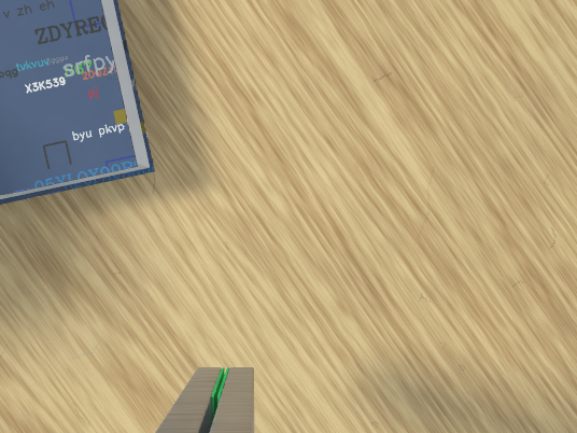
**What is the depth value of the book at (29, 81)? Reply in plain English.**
I'd say 0.137m.

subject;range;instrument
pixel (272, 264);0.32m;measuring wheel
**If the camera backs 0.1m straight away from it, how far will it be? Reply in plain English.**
It works out to 0.42m.

